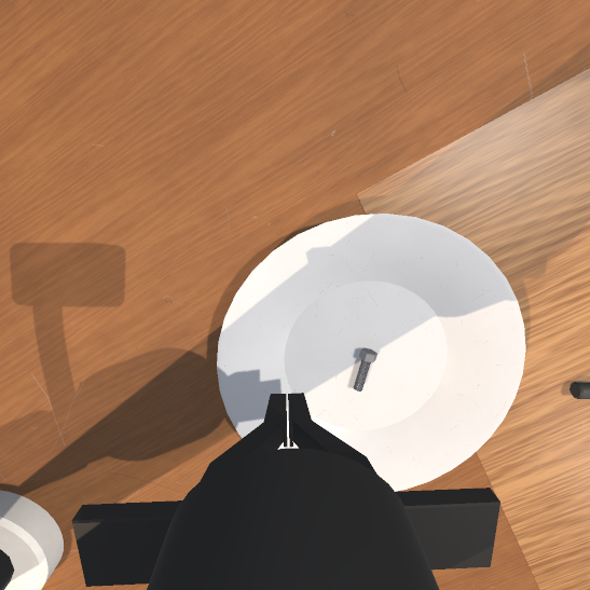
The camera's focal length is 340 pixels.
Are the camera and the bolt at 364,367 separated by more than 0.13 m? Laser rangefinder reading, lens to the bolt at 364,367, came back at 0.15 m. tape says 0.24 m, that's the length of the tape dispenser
Yes.
